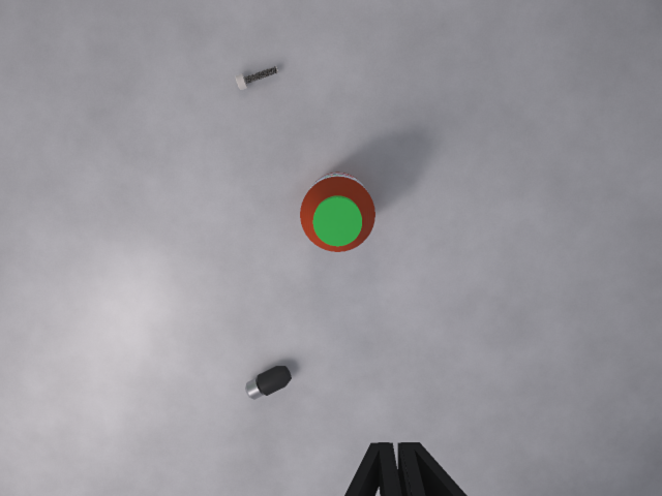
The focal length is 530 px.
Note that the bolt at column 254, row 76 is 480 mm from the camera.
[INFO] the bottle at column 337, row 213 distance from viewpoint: 376 mm
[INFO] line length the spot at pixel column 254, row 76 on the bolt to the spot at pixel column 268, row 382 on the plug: 293 mm
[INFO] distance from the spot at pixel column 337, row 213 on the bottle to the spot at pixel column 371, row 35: 202 mm
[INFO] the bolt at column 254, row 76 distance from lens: 480 mm
